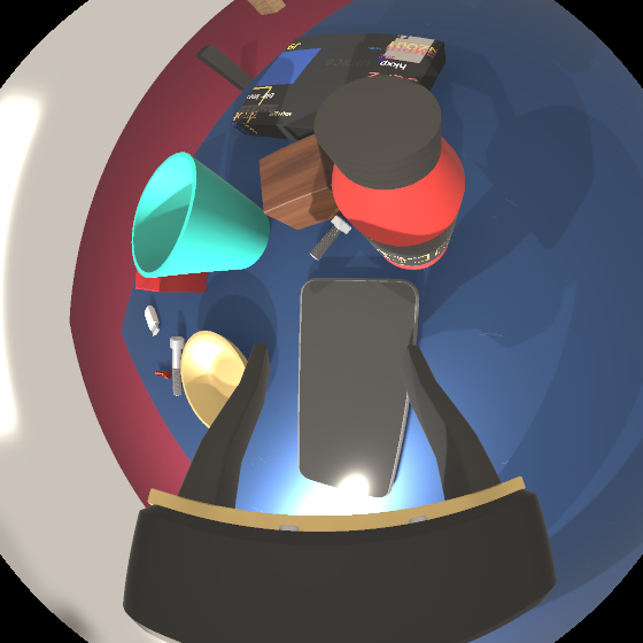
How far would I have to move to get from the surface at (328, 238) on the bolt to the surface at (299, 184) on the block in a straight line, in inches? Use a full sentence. As the crow flies, the surface at (328, 238) on the bolt to the surface at (299, 184) on the block is 1.6 inches.
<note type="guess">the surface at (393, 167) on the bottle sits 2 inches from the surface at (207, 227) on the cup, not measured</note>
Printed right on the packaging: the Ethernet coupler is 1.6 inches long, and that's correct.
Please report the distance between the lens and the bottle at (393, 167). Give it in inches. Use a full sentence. The bottle at (393, 167) is at a depth of 1.7 inches.
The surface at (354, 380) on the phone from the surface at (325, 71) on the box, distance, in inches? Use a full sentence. Going straight from the surface at (354, 380) on the phone to the surface at (325, 71) on the box covers 9.1 inches.
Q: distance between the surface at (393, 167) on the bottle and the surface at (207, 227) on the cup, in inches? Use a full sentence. Measured point to point, the surface at (393, 167) on the bottle and the surface at (207, 227) on the cup are 4.1 inches apart.
